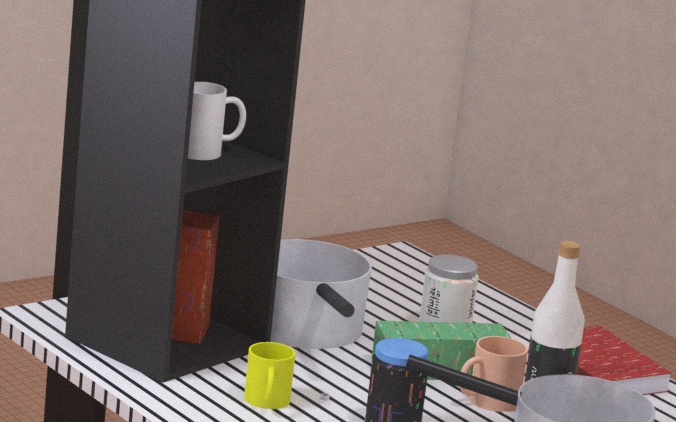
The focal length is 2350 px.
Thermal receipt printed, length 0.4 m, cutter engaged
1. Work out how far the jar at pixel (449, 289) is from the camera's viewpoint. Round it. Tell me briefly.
3.8 m.
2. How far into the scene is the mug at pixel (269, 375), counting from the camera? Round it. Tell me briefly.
The mug at pixel (269, 375) sits about 3.5 m away.
